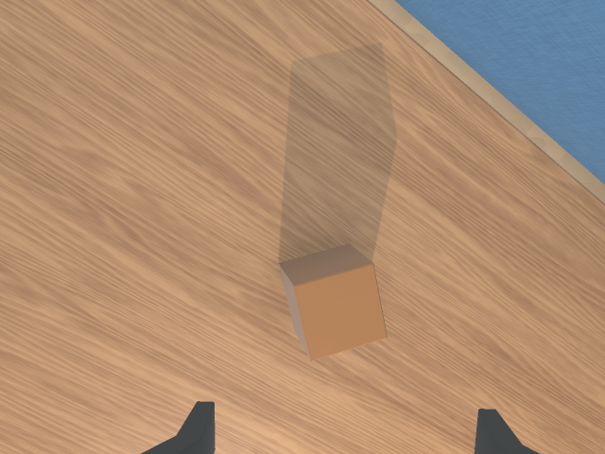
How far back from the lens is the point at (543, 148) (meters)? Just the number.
1.428
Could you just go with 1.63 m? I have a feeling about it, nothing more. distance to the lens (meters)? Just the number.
1.428
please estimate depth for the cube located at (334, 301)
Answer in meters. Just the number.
0.341
